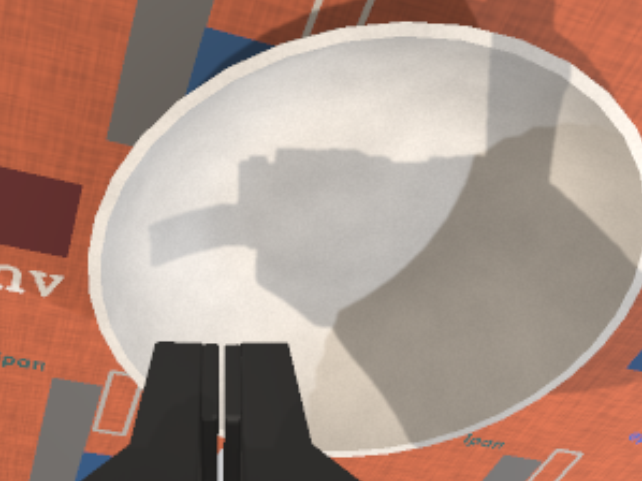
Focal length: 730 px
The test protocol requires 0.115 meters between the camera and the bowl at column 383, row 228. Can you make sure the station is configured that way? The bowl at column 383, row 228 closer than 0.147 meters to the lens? no
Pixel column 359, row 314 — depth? 0.234 meters
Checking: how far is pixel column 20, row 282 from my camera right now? 0.216 meters
